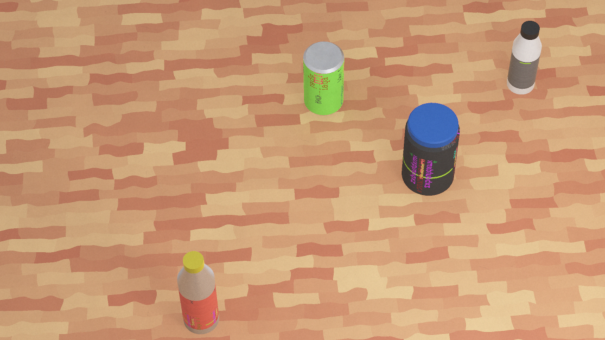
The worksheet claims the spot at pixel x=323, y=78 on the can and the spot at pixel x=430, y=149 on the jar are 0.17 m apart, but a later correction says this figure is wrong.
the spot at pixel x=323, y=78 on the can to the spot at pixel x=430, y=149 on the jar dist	0.23 m
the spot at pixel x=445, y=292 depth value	2.34 m
